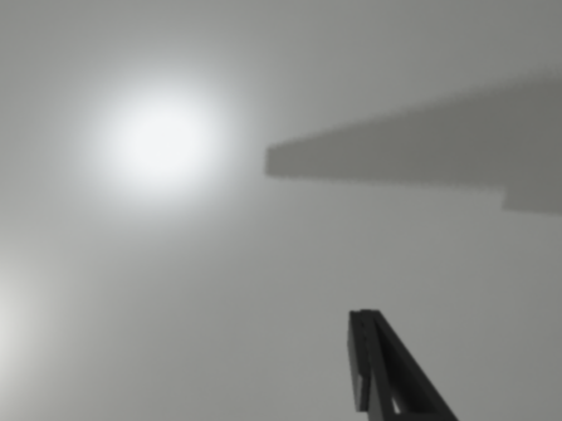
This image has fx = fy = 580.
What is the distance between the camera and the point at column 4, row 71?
0.158 m
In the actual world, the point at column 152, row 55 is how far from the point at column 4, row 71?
0.045 m
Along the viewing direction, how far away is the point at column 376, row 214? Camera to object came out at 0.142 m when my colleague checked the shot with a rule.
0.142 m
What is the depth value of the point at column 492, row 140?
0.13 m
